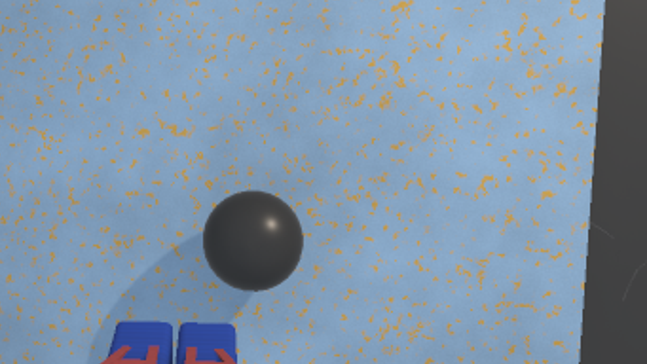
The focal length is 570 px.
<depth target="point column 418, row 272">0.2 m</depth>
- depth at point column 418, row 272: 0.2 m.
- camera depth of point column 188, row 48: 0.197 m.
